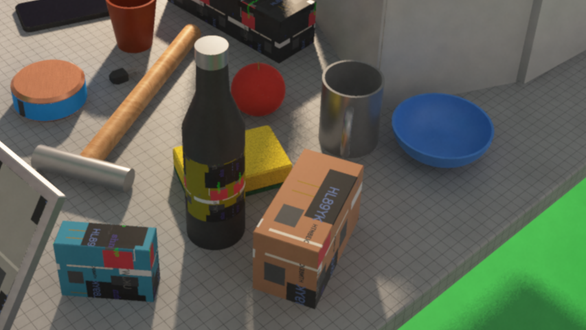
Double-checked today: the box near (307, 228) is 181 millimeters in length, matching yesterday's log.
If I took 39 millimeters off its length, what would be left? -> 142 millimeters
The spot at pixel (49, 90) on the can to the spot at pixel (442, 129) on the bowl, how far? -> 573 millimeters
